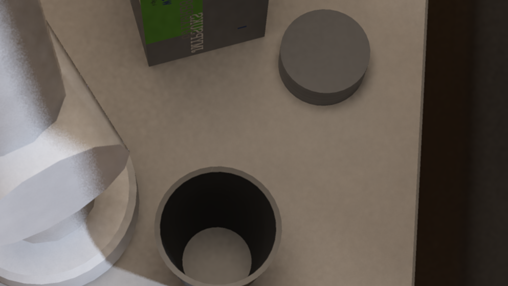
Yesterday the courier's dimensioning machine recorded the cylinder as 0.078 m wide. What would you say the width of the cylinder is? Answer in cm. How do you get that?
True size = 7.8 cm (as stated)
There's nothing to calculate: the width is 7.8 cm.
